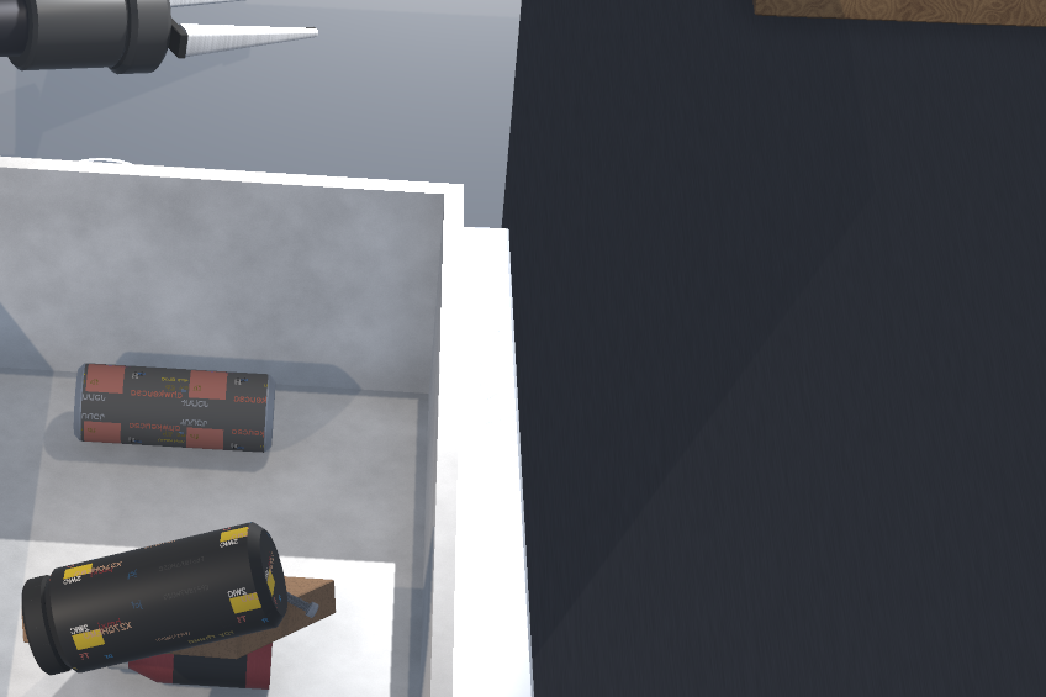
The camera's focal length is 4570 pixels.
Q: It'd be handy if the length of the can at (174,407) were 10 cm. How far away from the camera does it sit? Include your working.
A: Actual size ≈ 13.4 cm
Opposite edges: (74, 401), (272, 413)
Apparent size = √((272 - 74)² + (413 - 401)²) = 198 px
Distance from the camera = focal length · actual size / apparent size = 4570 · 13.4 / 198 = 309.3 cm
